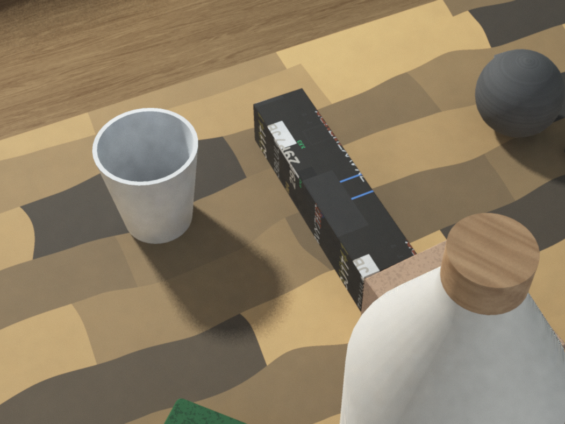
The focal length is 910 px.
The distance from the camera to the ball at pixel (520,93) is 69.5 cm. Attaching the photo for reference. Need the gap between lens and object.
The ball at pixel (520,93) sits 69.5 cm from the camera.
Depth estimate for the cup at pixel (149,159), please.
The depth of the cup at pixel (149,159) is 68.6 cm.
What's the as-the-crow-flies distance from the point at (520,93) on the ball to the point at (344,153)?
The straight-line distance between the point at (520,93) on the ball and the point at (344,153) is 14.5 cm.
